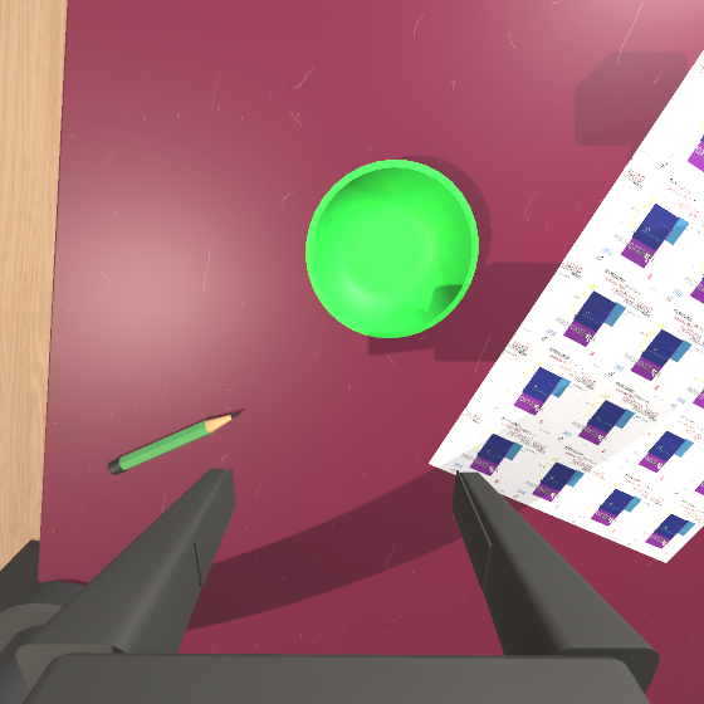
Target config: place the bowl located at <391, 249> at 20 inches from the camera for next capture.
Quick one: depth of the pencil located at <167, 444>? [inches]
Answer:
about 8.9 inches
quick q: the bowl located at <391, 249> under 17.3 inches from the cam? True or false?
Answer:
true
